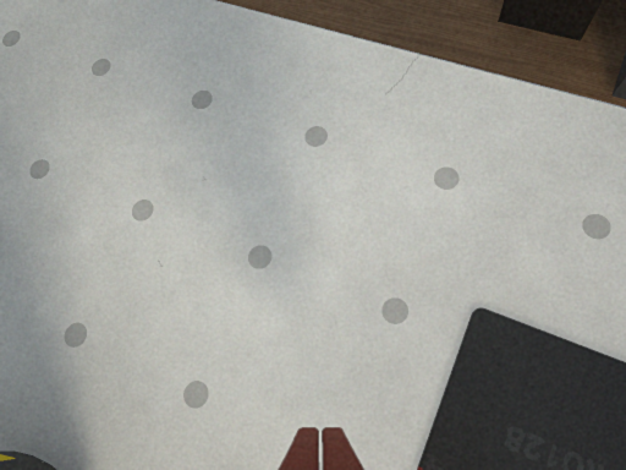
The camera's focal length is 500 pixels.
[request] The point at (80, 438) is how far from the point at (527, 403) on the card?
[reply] 0.138 meters.
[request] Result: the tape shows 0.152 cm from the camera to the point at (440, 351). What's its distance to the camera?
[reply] That 0.152 cm doesn't fit this picture. I'd estimate 0.152 meters.
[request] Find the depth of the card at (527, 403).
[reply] 0.144 meters.
